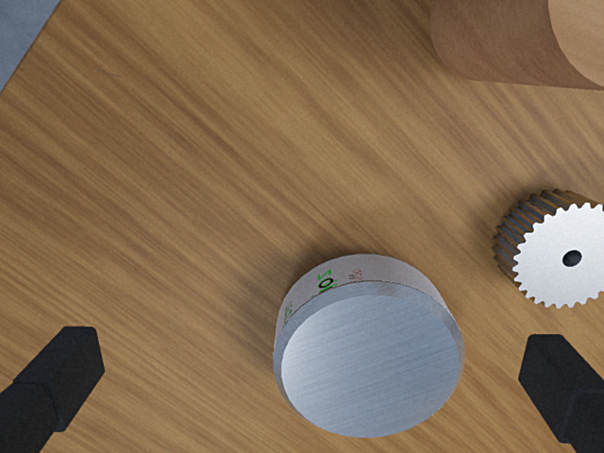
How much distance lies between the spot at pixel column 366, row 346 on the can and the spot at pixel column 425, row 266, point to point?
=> 5.2 centimeters.
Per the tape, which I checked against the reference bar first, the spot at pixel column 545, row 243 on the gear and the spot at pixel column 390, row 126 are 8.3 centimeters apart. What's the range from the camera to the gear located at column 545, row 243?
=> 17.5 centimeters.
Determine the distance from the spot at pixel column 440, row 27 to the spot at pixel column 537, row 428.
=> 23.1 centimeters.
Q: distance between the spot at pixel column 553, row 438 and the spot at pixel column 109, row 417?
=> 26.5 centimeters.
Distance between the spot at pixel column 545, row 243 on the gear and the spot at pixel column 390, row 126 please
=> 8.3 centimeters.
